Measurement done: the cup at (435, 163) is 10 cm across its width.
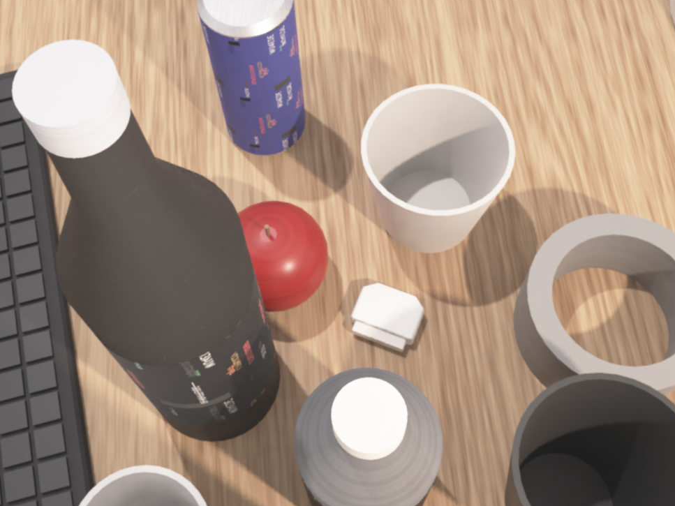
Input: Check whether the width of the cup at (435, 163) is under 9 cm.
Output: no
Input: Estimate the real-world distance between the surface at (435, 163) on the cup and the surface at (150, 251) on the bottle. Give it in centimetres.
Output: roughly 34.6 cm
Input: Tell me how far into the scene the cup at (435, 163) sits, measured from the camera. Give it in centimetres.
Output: roughly 66.6 cm
